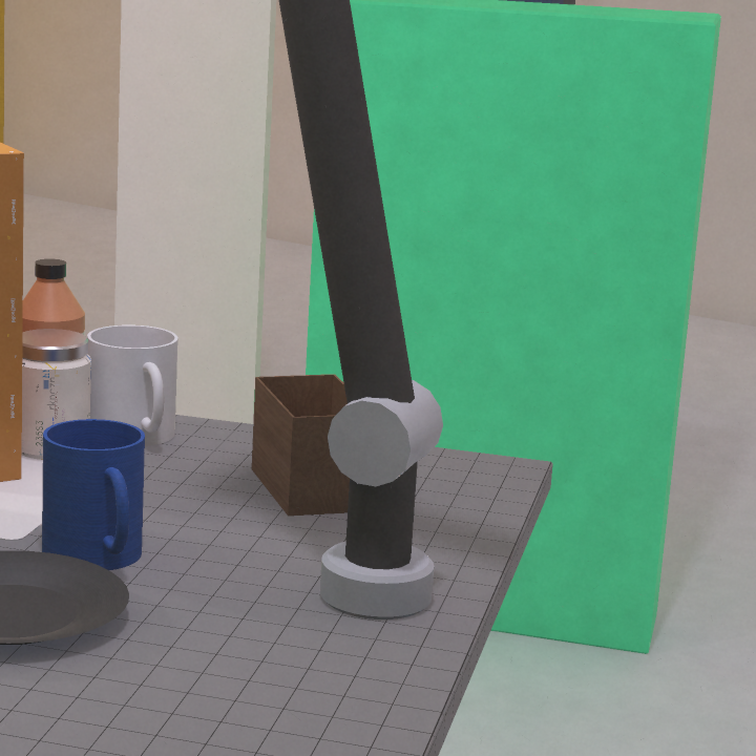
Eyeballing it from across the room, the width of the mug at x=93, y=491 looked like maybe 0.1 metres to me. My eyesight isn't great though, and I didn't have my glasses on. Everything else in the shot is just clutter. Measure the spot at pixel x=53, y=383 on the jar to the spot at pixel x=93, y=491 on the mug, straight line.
approx 0.27 metres

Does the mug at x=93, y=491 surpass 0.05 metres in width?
Yes.

